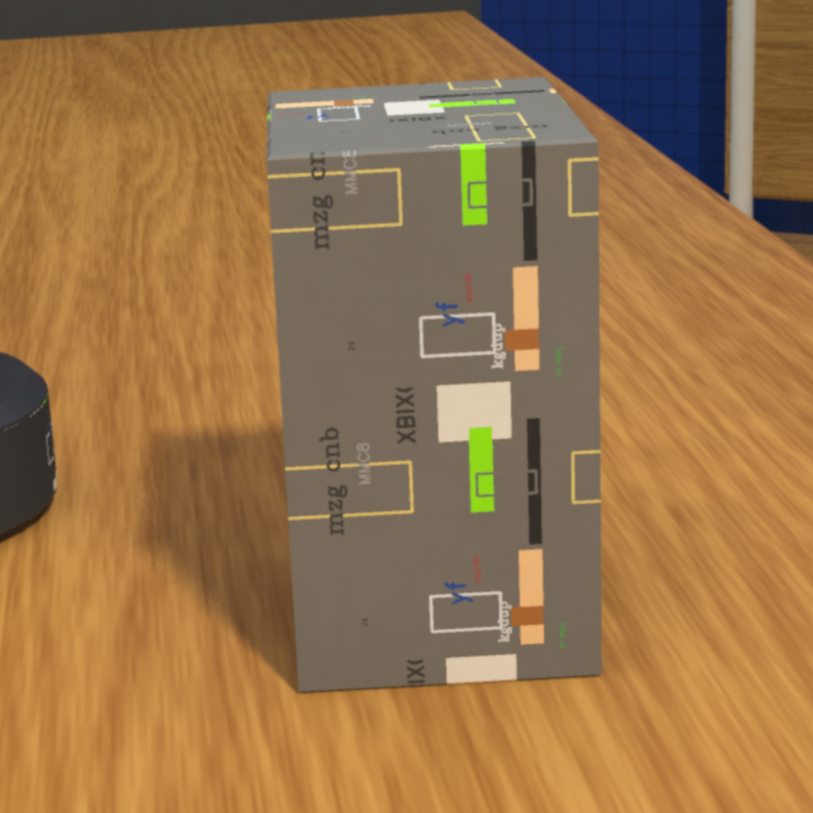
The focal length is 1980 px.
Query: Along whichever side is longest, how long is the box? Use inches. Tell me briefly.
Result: Looks like 5.1 inches.
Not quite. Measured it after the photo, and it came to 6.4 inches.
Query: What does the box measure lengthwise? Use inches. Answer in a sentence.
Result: The answer is 6.4 inches.
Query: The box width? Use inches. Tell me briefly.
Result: 3.1 inches
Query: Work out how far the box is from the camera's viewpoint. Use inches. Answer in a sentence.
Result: The depth is 19.2 inches.
